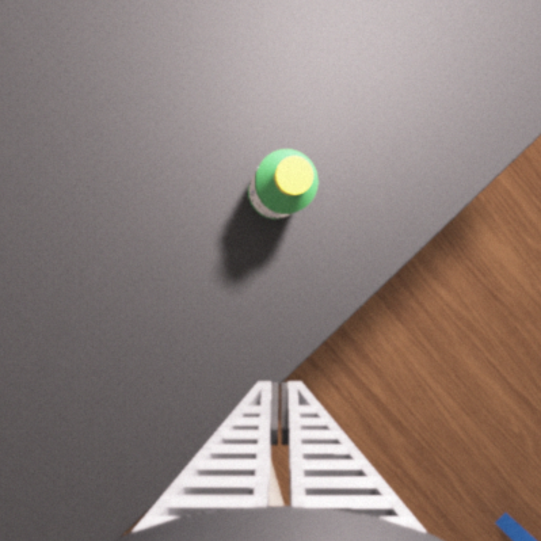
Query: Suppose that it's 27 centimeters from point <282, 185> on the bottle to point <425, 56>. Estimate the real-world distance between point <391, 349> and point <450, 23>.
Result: I get 115.9 centimeters.
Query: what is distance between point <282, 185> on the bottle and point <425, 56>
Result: I get 27 centimeters.
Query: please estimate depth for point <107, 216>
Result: 47.3 centimeters.
